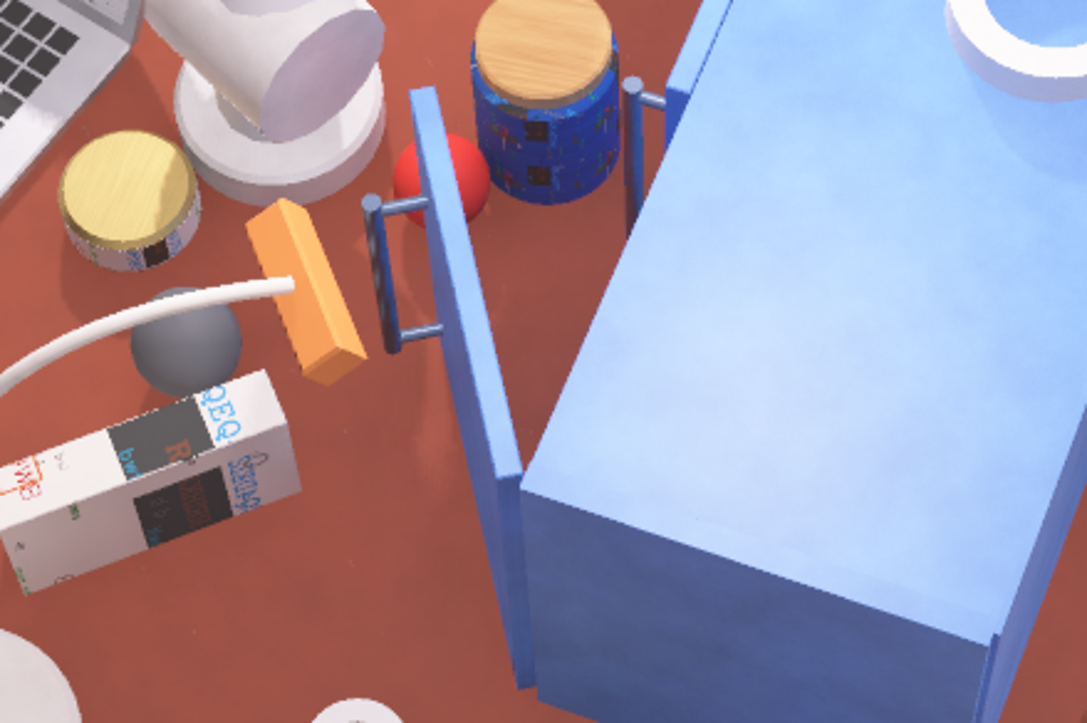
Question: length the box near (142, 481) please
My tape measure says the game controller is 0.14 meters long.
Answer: Estimated 0.17 meters.

